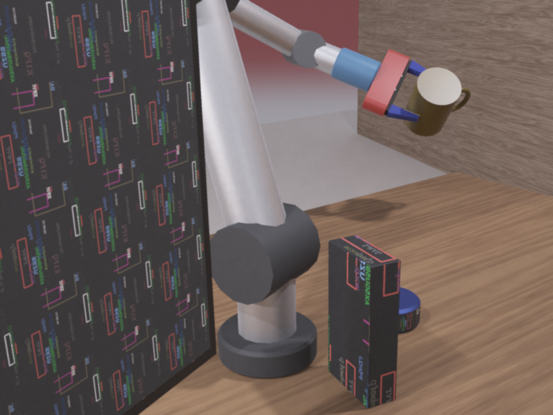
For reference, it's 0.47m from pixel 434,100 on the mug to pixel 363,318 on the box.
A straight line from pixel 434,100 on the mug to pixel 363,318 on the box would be 0.47m long.
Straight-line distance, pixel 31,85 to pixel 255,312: 0.367m.
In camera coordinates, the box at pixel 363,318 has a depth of 0.567m.
